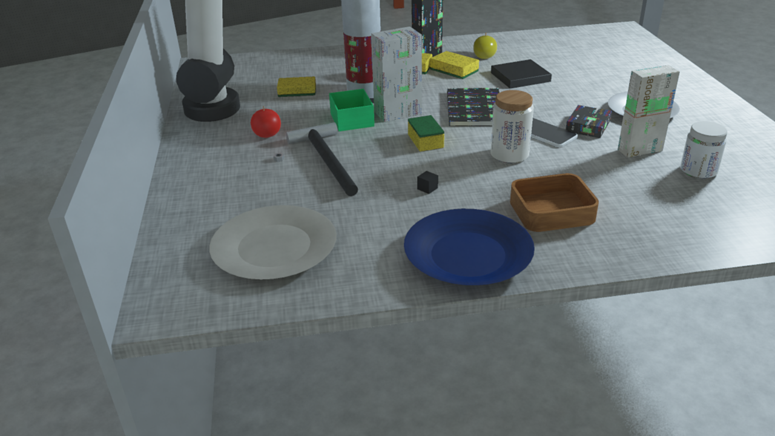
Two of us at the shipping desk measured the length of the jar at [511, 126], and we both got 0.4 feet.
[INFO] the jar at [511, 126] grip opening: 0.2 feet
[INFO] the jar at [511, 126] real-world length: 0.4 feet
